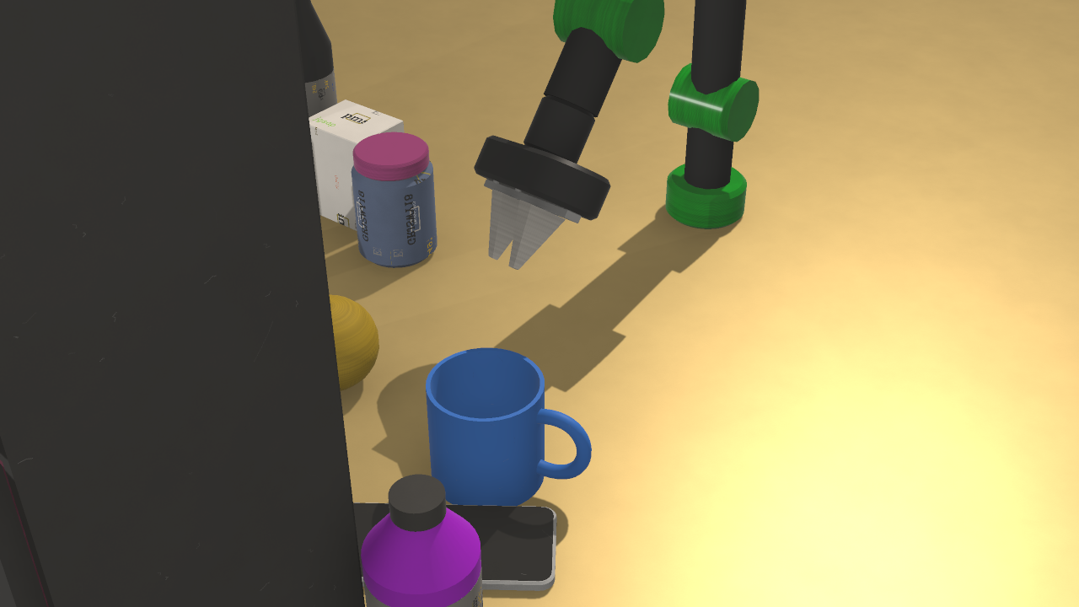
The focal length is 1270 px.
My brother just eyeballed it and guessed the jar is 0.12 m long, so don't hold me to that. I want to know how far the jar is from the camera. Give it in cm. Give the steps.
Actual span: about 11.5 cm
Endpoints: (389, 132), (398, 267)
Span in the image = sqrt((398 - 389)^2 + (267 - 132)^2) = 135 px
Distance from the camera = focal length * actual span / span in the image = 1270 * 11.5 / 135 = 108.2 cm
